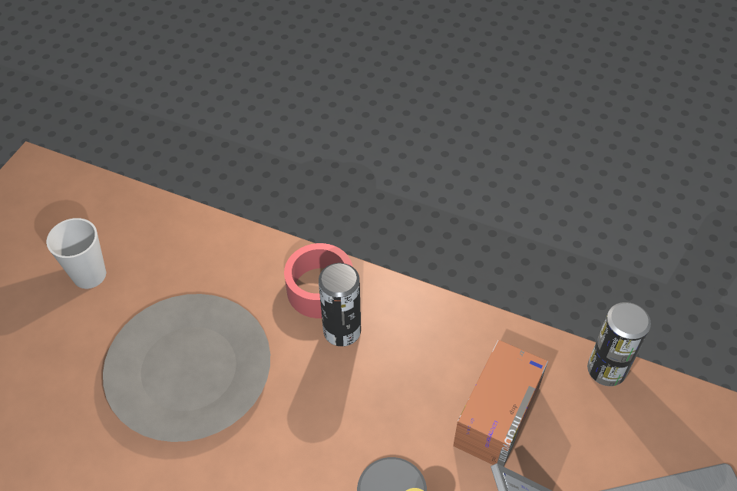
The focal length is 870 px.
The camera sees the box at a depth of 106.7 cm.
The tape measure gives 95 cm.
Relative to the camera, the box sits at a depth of 95 cm.
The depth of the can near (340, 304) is 98.9 cm.
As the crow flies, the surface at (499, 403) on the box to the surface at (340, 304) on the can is 20.9 cm.
